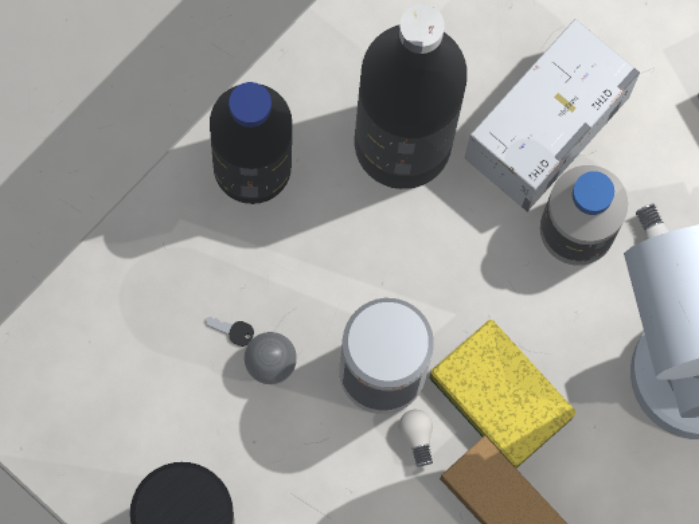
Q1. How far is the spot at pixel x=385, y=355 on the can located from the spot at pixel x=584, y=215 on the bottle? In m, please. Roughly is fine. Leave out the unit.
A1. 0.2

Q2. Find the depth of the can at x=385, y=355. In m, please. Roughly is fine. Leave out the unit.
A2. 2.1

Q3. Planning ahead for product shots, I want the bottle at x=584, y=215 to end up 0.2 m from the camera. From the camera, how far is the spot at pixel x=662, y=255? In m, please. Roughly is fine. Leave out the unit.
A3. 1.8

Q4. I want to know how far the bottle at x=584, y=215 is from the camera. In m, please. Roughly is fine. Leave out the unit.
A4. 2.1

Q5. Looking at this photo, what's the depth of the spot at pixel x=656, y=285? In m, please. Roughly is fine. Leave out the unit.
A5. 1.8

